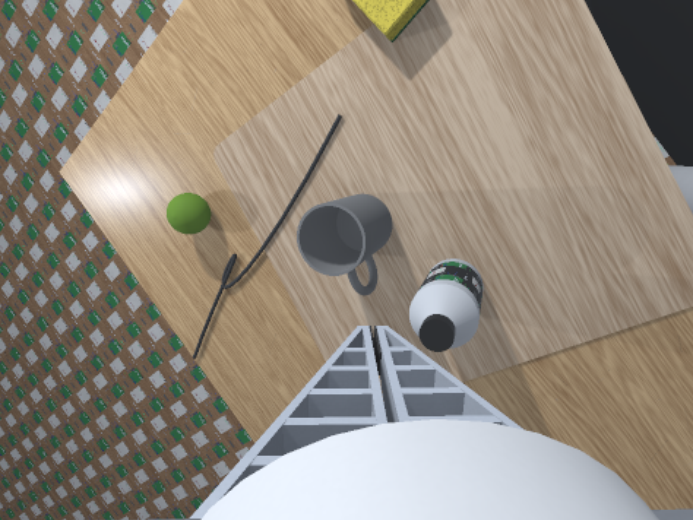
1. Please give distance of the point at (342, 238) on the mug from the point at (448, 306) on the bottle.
About 19 cm.
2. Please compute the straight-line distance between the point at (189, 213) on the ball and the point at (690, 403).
About 61.7 cm.
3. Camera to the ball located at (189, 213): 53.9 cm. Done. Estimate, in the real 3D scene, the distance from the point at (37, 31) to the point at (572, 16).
About 214.1 cm.
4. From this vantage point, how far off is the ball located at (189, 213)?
53.9 cm.
